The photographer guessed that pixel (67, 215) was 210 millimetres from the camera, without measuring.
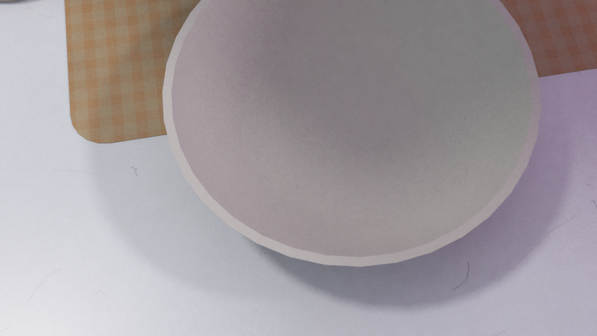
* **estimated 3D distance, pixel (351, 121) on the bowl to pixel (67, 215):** 107 millimetres
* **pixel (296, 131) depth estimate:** 291 millimetres
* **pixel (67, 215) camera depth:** 284 millimetres
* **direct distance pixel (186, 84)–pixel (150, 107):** 31 millimetres
